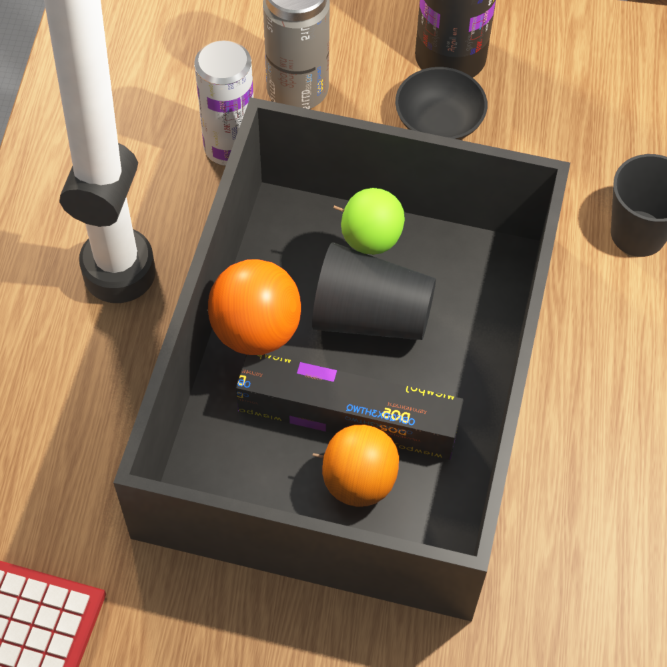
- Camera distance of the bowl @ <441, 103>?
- About 145 centimetres.
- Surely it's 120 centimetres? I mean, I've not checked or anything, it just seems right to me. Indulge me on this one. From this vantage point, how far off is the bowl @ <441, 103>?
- About 145 centimetres.
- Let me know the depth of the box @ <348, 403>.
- About 123 centimetres.
